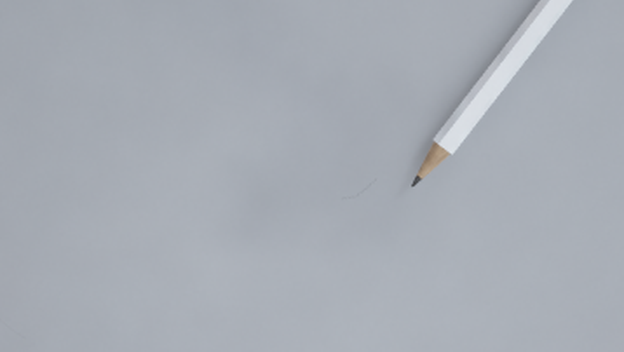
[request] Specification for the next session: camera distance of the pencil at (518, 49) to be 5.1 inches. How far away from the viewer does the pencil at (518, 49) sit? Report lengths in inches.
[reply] 6.1
